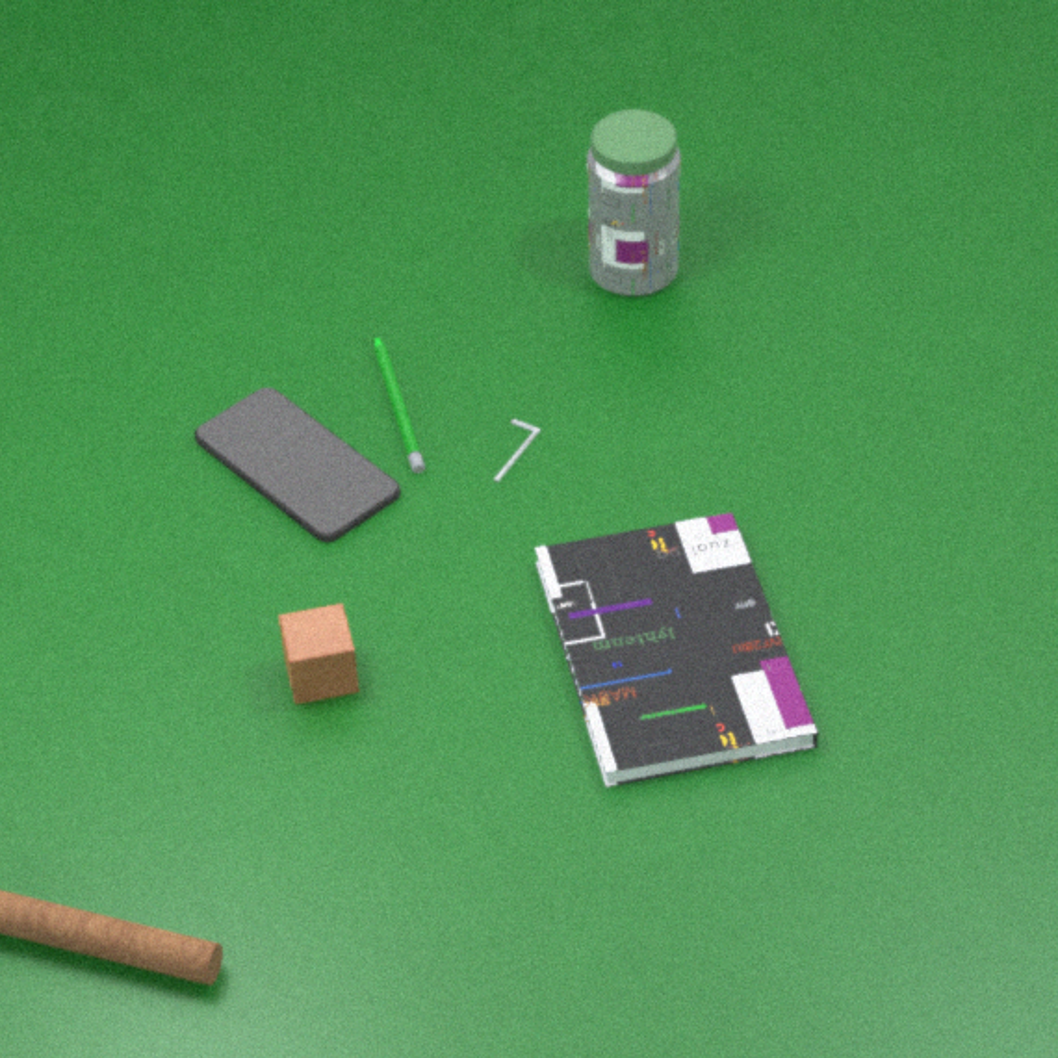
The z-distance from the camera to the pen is 197 cm.
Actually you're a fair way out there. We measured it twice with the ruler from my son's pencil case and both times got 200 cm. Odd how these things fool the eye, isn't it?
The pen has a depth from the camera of 200 cm.
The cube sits 179 cm from the camera.
